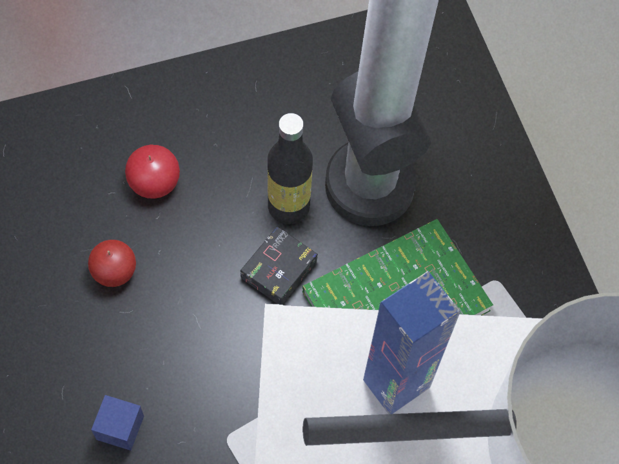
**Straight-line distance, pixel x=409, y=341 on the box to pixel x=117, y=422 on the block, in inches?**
around 27.5 inches

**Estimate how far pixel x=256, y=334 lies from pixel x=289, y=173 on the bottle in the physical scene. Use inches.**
around 9 inches

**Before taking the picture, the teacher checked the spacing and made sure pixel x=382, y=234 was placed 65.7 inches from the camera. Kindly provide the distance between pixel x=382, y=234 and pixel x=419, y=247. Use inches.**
around 2.5 inches

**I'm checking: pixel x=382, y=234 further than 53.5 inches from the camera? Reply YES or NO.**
YES

